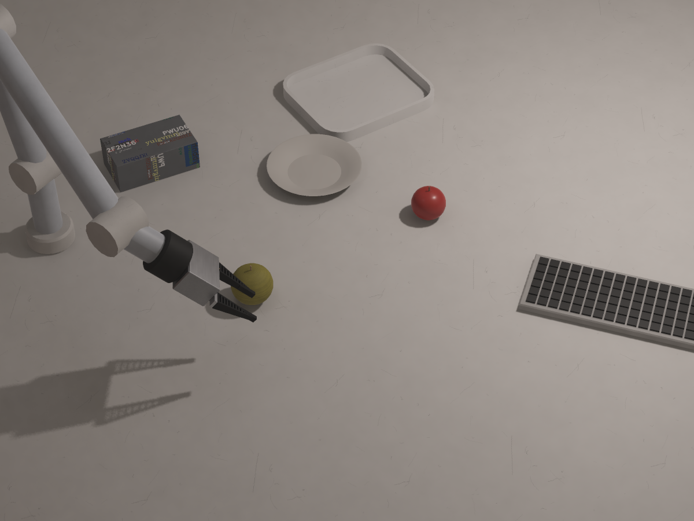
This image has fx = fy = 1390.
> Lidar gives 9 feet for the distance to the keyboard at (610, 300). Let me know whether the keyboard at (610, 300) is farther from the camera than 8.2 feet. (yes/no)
yes
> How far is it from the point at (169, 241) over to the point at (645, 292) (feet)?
3.2 feet
